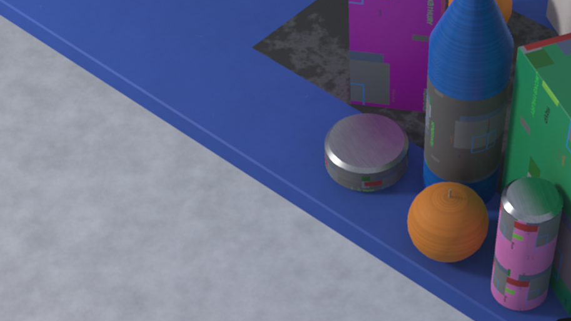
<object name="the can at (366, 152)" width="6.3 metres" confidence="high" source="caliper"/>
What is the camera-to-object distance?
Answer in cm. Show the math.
6.3 metres can't be right, so I'll go by the picture.
Real span: about 8.3 cm
Endpoints: (324, 152), (408, 152)
Span in pixels = 408 - 324 = 84 px
Focal length: about 1210 px
Distance from the camera = focal length * real span / span in pixels = 1210 * 8.3 / 84 = 119.6 cm
